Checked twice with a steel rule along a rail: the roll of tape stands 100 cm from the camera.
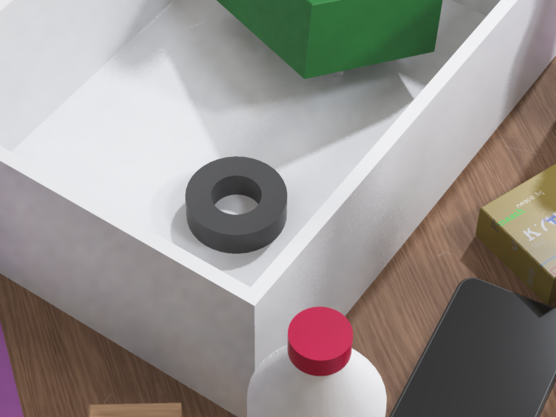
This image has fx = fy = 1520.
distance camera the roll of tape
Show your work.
Distance ≈ 100.0 cm (from the question)
So the depth is 100.0 cm.
